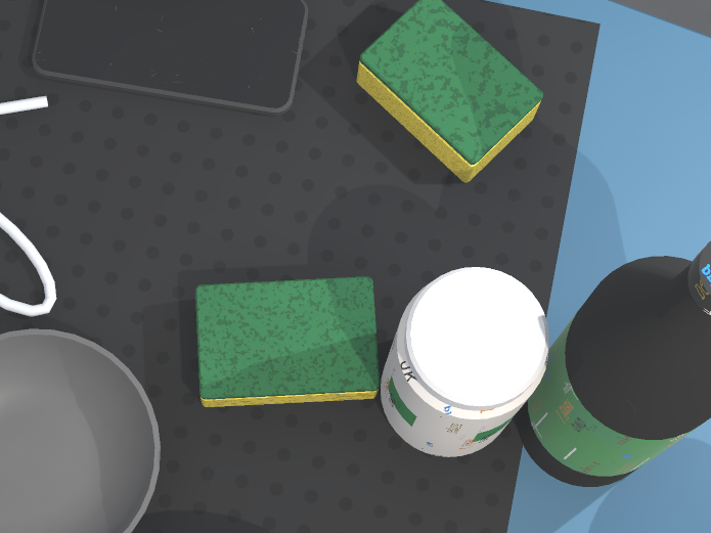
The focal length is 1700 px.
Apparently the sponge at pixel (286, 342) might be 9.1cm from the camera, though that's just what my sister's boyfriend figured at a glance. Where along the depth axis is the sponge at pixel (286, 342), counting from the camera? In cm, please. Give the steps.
Real span ≈ 6.5 cm
Edges: (284, 280), (290, 402)
Span in pixels = sqrt((290 - 284)^2 + (402 - 280)^2) = 122 px
Depth = focal length * real span / span in pixels = 1700 * 6.5 / 122 = 90.6 cm
